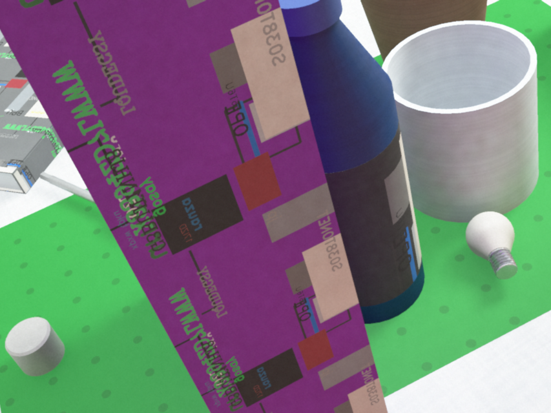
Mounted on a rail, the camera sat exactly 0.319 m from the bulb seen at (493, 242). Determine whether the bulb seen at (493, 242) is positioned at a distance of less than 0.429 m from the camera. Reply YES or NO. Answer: YES.
